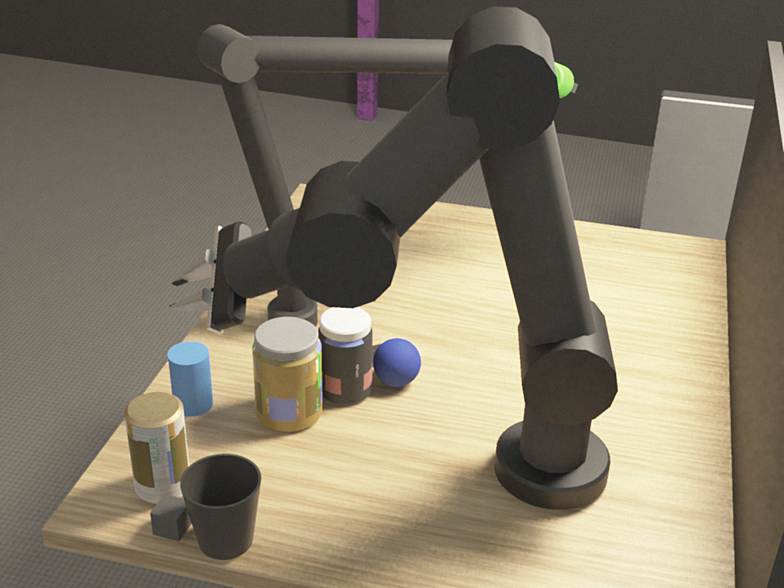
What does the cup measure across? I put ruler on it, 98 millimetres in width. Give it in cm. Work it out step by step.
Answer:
Real size ≈ 9.8 cm (given)
So the width is 9.8 cm.
